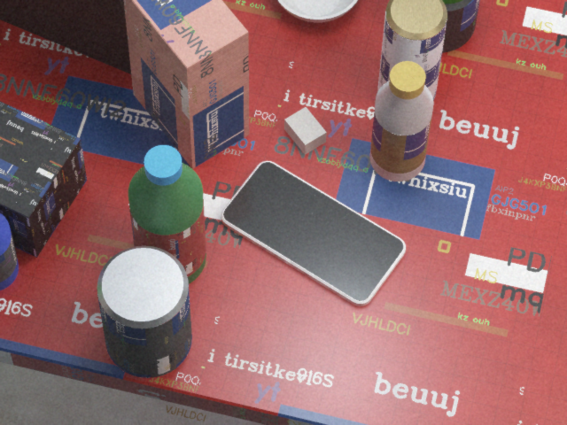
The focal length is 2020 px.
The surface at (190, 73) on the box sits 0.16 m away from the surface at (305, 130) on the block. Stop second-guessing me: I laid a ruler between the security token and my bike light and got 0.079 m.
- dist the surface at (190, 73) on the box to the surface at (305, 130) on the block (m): 0.16
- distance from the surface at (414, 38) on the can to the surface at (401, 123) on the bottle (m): 0.07
